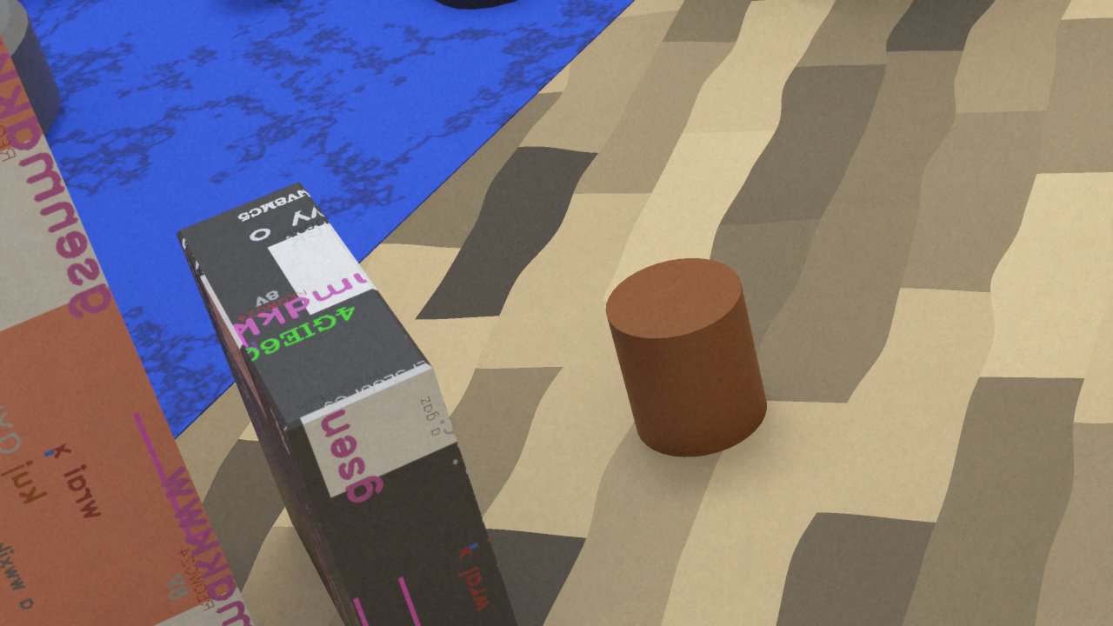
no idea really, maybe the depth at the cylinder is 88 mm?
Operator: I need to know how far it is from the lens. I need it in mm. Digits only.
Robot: 381
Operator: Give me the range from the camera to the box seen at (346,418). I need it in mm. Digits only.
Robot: 309
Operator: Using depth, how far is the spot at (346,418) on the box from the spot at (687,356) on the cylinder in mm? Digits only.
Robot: 93
